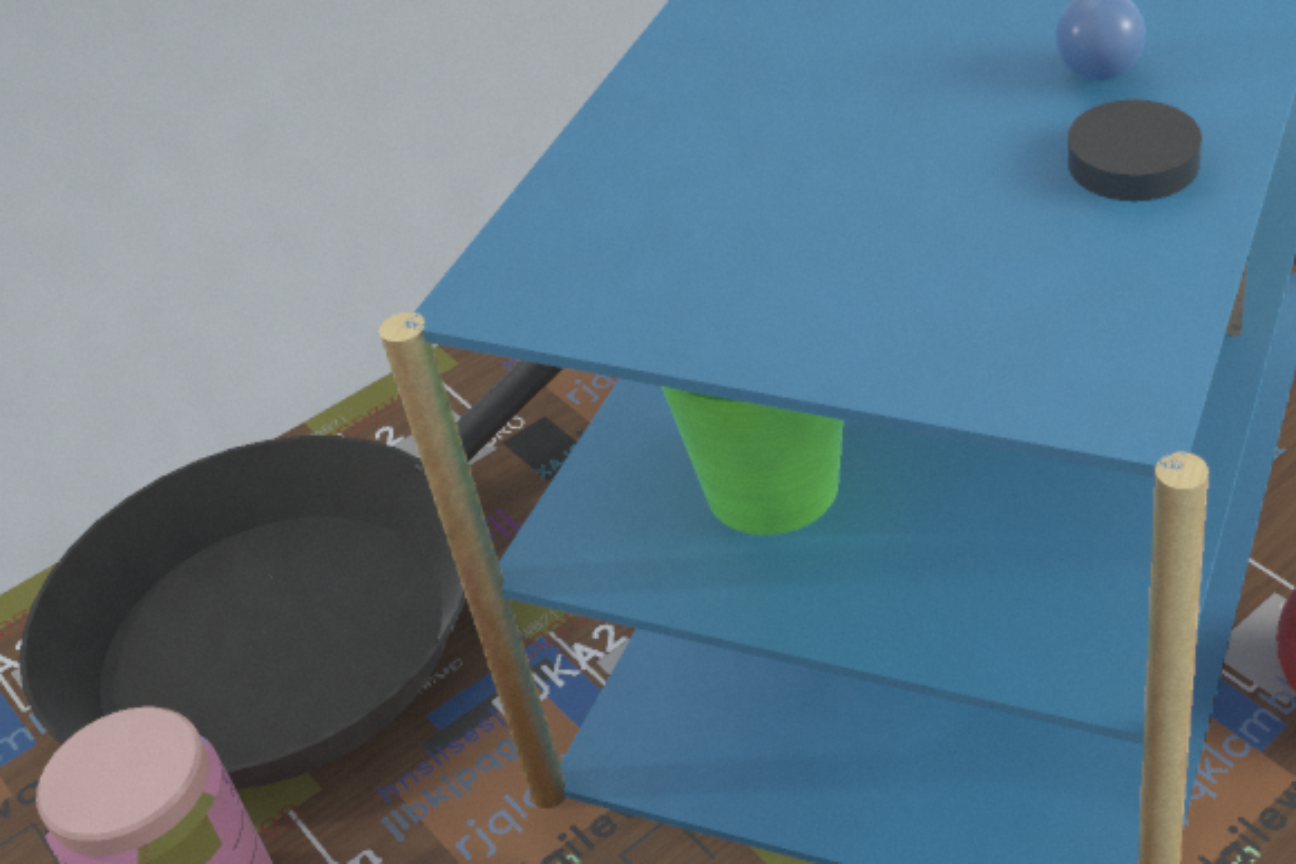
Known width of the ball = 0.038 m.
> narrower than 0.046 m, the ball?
yes
